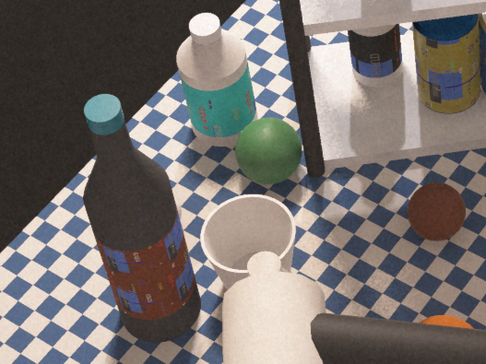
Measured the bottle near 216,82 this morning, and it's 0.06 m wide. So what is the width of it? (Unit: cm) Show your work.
Physical span ≈ 6.0 cm (from the question)
No estimate is needed, so the answer is 6.0 cm.
